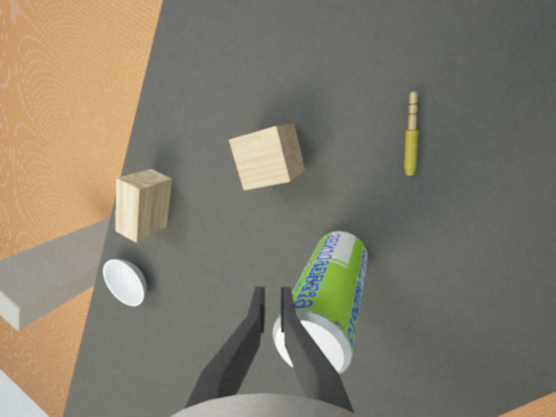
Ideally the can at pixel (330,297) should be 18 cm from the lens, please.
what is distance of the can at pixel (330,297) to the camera 18.3 cm.
